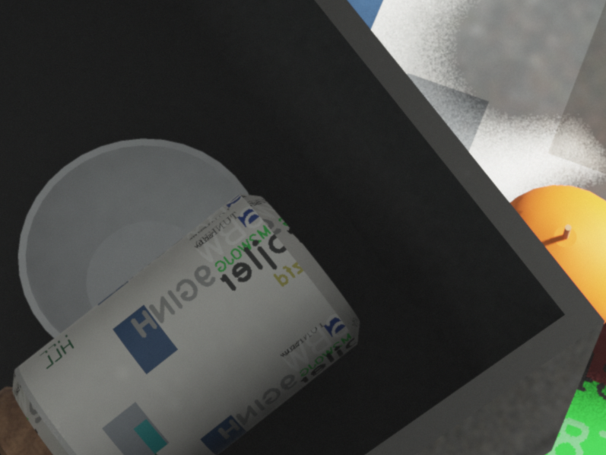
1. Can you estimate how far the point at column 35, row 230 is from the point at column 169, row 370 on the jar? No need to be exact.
13 cm
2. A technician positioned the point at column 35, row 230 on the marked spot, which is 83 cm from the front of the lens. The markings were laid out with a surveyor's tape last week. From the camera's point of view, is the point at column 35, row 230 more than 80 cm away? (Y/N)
Y
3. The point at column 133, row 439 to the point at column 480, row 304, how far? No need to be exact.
15 cm
